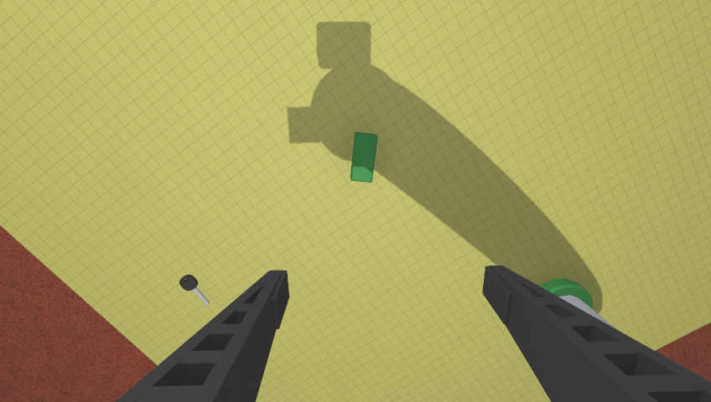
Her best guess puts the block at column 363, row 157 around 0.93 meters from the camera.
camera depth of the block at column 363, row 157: 0.381 meters
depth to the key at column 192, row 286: 0.452 meters
